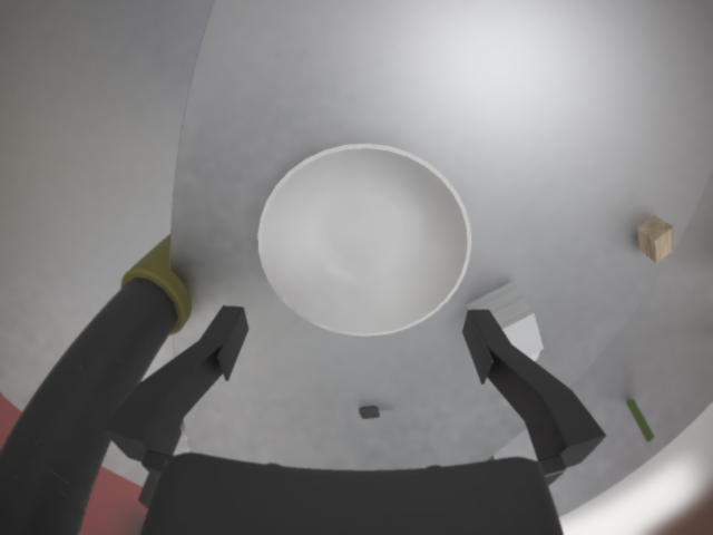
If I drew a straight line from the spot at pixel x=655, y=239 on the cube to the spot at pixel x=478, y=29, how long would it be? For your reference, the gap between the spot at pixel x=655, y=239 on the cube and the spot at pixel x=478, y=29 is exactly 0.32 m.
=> 0.32 m
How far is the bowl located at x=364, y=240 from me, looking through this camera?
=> 0.322 m
